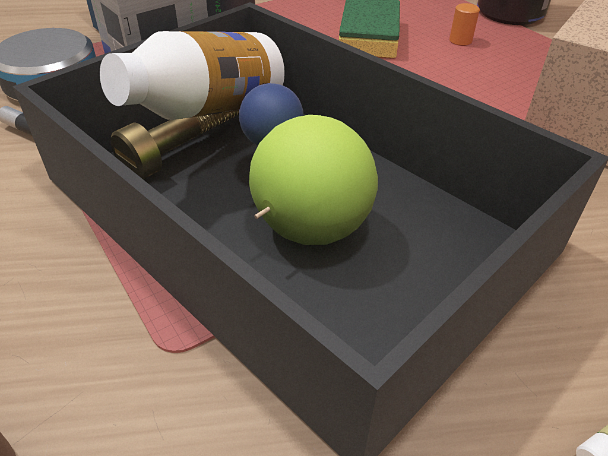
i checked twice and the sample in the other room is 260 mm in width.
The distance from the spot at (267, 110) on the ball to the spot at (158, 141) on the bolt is 93 mm.
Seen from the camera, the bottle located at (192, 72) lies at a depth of 329 mm.
